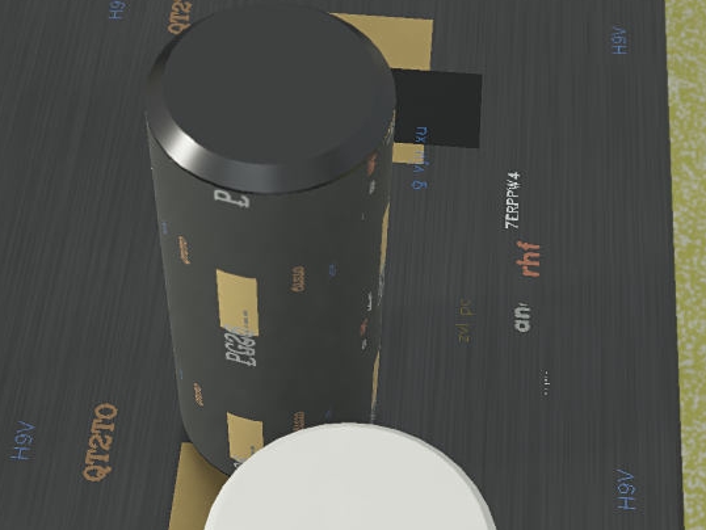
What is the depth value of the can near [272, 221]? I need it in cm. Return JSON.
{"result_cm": 35.1}

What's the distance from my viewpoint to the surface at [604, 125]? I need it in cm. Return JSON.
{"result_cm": 52.6}

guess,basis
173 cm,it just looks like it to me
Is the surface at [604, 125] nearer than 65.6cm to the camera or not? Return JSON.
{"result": true}

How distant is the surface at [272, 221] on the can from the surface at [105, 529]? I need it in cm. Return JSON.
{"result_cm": 12.9}

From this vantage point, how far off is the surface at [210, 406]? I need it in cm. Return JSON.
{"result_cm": 42.3}

